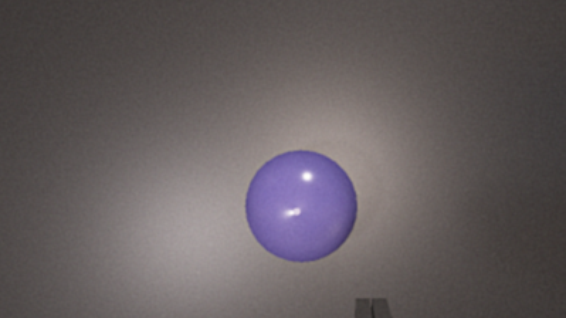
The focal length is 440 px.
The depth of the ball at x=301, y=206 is 231 millimetres.
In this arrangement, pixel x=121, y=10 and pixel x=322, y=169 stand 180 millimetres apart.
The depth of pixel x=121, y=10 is 317 millimetres.
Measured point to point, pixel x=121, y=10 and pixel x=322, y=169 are 180 millimetres apart.
